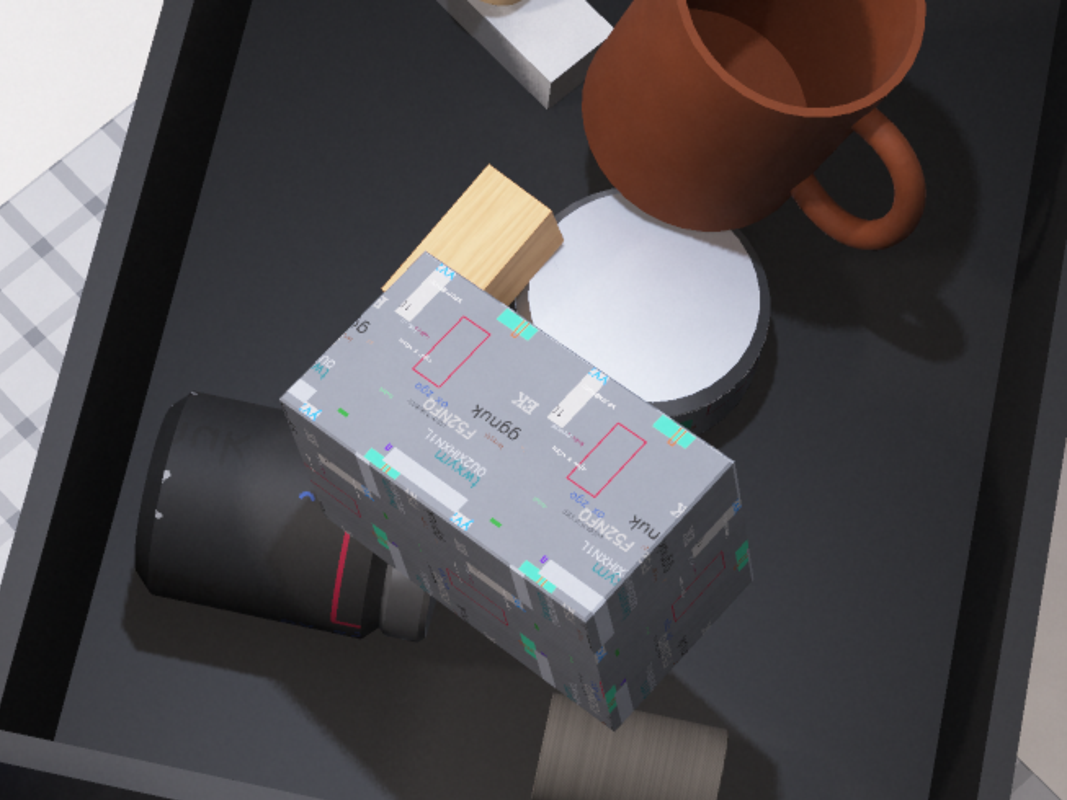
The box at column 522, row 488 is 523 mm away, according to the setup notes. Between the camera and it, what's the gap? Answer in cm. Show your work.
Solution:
Depth ~ 52.3 cm (as stated)
No estimate is needed, so the answer is 52.3 cm.
